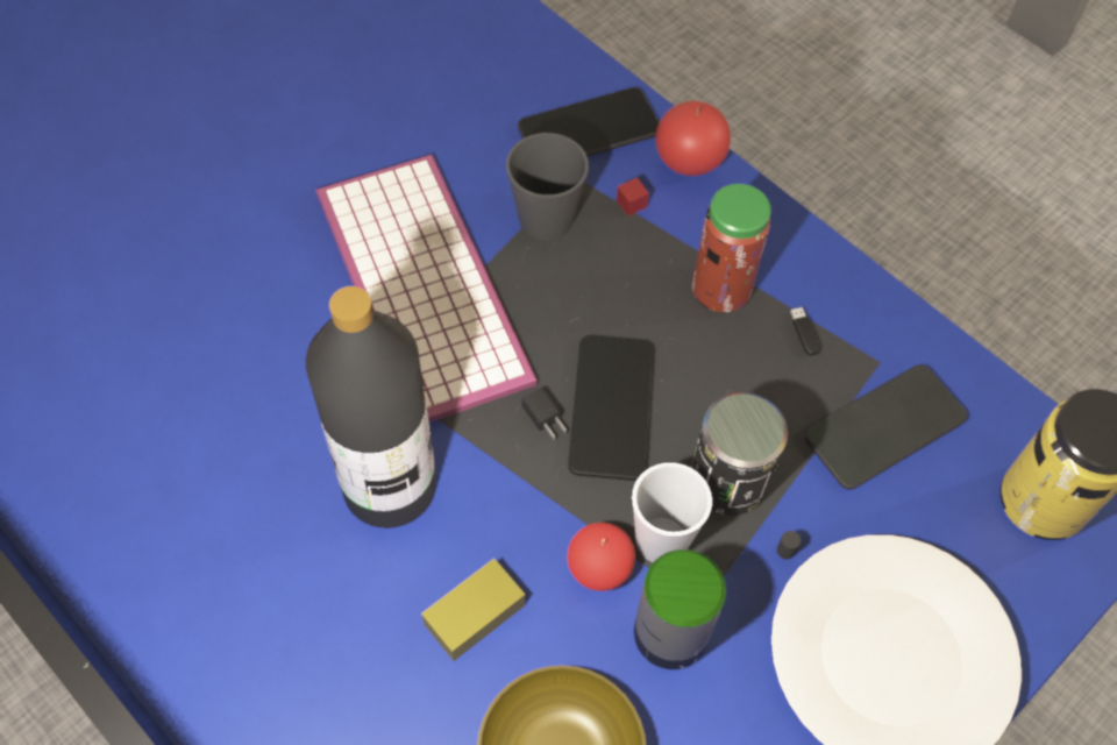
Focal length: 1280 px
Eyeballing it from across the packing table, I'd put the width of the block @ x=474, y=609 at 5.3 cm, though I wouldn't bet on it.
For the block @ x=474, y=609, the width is 4.8 cm.
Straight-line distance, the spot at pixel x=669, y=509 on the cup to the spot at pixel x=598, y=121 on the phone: 47.4 cm.
